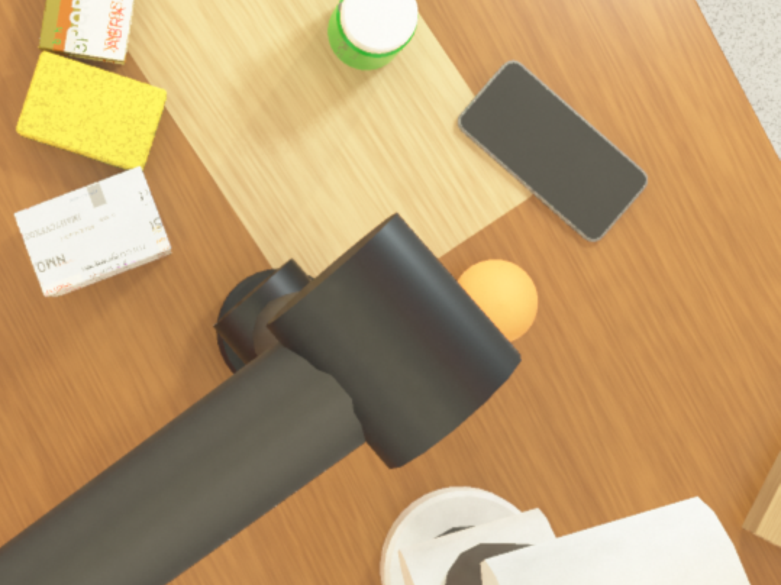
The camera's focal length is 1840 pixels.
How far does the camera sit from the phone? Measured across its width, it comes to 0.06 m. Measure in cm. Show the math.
Actual size ≈ 6.0 cm (from the question)
Edge pixels: (523, 184), (581, 117)
Size in pixels = √((581 − 523)² + (184 − 117)²) = 89 px
Depth = focal length × actual size / size in pixels = 1840 × 6.0 / 89 = 124.0 cm
